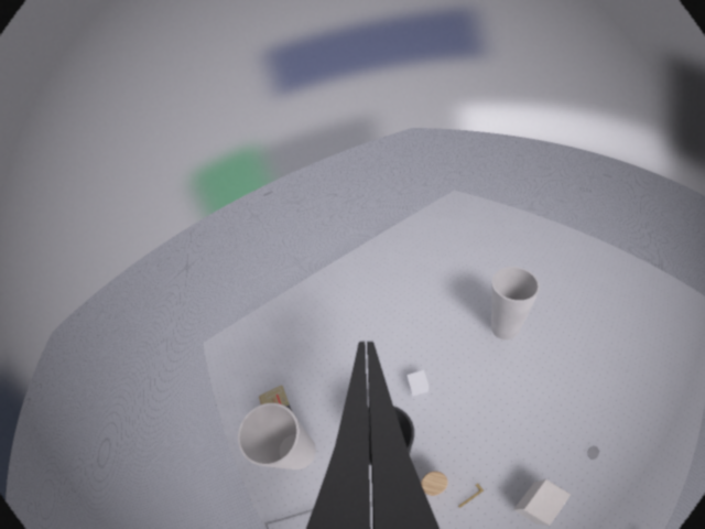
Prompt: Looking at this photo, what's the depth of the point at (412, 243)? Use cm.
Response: 69.2 centimeters

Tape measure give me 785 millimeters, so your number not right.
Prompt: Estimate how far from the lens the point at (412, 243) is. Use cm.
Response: 78.5 centimeters

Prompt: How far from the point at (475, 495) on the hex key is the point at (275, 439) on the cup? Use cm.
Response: 34.2 centimeters

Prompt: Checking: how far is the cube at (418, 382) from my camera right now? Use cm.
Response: 40.4 centimeters

